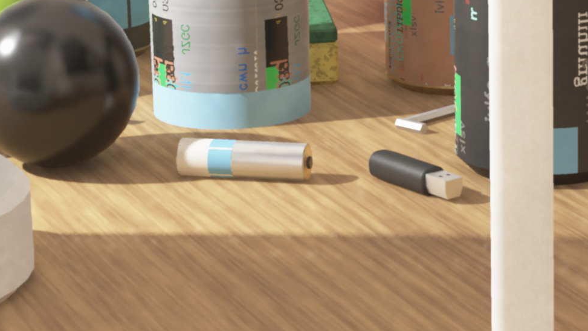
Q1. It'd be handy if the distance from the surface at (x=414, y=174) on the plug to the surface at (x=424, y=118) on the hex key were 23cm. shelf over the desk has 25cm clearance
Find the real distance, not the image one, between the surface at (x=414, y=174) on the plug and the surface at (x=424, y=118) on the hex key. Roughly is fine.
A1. Approx. 10cm

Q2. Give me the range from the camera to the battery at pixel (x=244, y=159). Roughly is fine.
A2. Approx. 101cm

